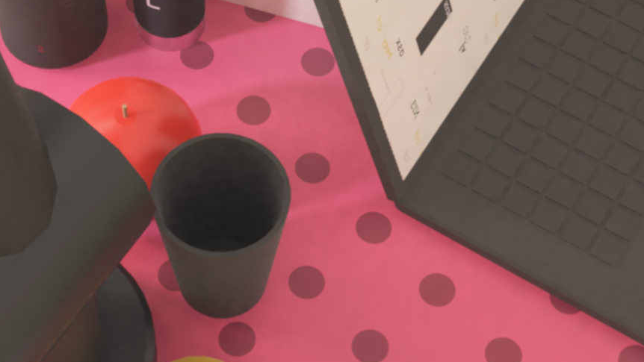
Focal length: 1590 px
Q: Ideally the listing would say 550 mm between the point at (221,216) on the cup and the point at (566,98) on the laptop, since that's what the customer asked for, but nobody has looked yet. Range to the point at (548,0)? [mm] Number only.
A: 988
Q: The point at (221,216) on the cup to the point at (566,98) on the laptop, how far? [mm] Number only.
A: 224
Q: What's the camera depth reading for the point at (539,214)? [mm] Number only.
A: 916
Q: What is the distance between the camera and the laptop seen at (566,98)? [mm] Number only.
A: 955
